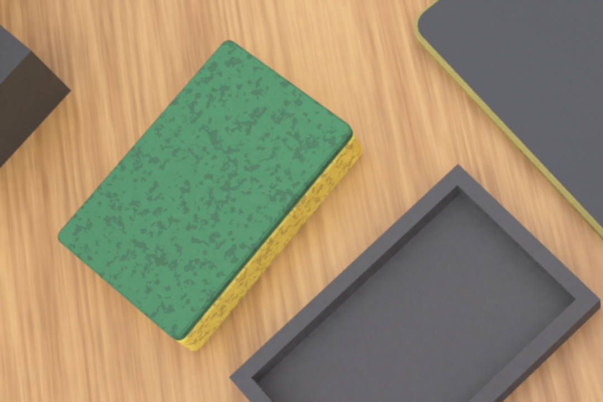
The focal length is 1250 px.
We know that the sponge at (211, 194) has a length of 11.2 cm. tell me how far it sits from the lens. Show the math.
Real size = 11.2 cm, as given
Edges: (124, 296), (297, 88)
Apparent size = √((297 − 124)² + (296 − 88)²) = 271 px
Distance = focal length × real size ÷ apparent size = 1250 × 11.2 ÷ 271 = 51.7 cm
